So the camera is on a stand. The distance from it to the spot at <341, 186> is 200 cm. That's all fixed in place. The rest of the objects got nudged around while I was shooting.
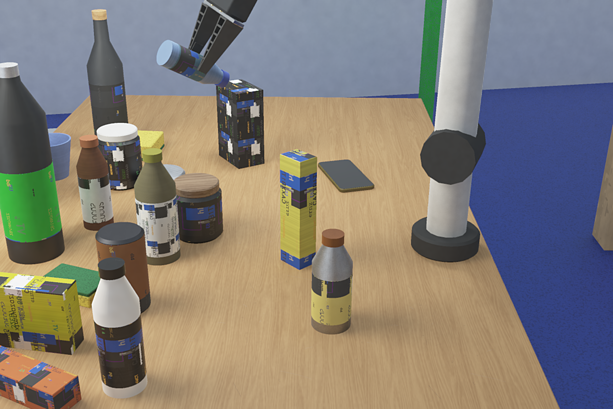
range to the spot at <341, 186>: 200 cm
